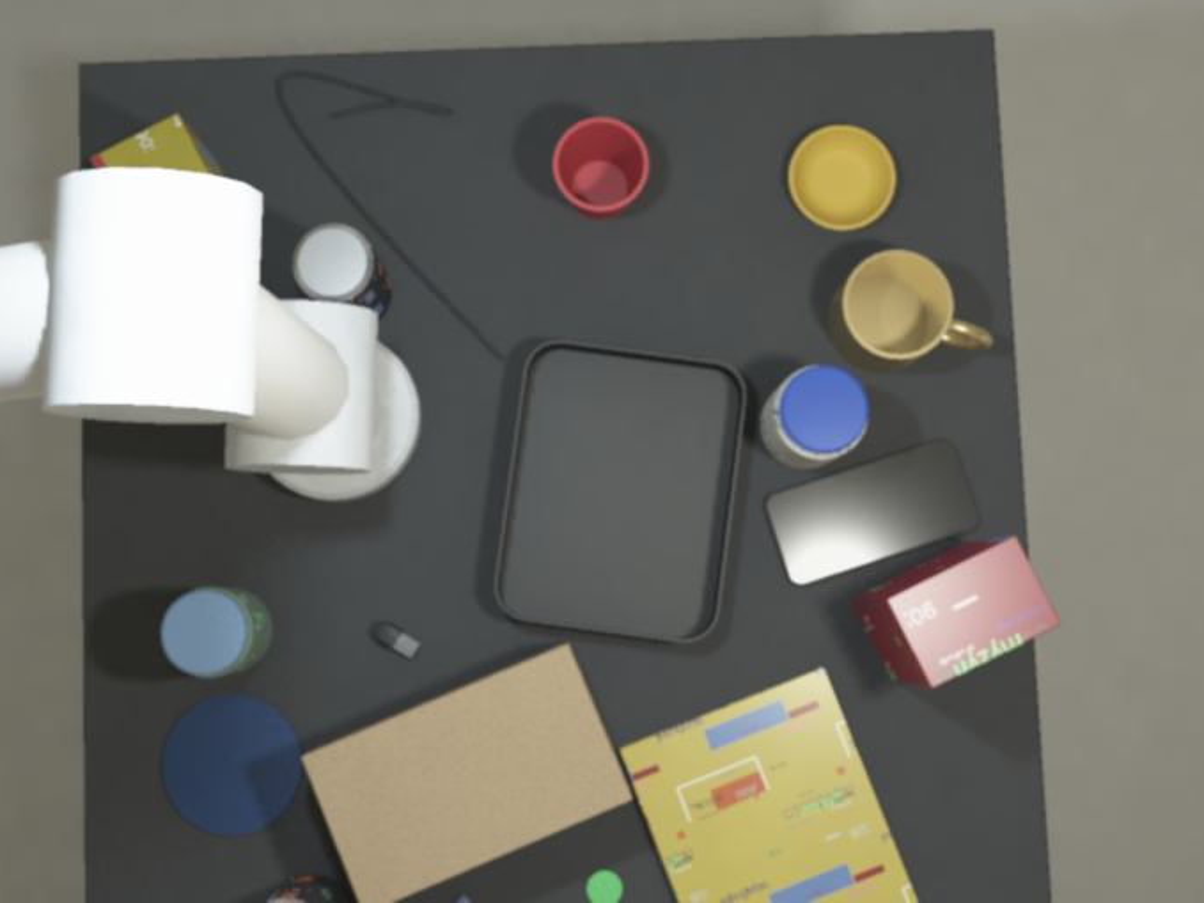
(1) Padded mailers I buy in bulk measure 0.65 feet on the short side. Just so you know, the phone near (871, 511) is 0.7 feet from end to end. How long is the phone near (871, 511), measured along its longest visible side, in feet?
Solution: 0.7 feet
